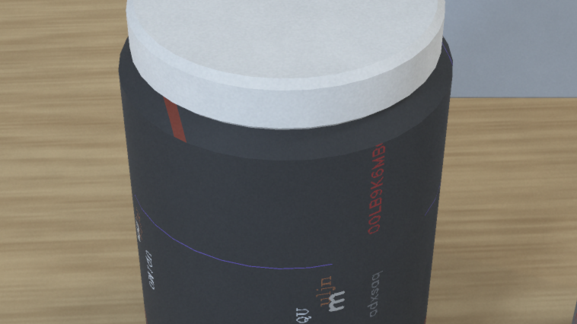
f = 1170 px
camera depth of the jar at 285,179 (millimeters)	284
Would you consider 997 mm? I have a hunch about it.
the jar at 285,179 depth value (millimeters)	284
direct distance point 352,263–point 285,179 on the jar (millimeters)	36
